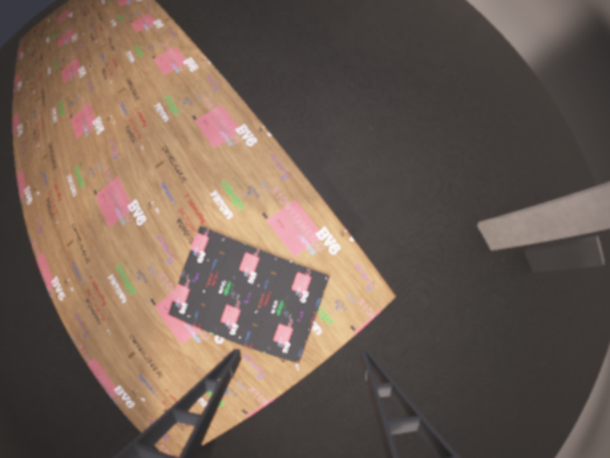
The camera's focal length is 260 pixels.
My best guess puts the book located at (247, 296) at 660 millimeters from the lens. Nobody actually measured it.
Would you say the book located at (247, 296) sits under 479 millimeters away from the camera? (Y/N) Y.
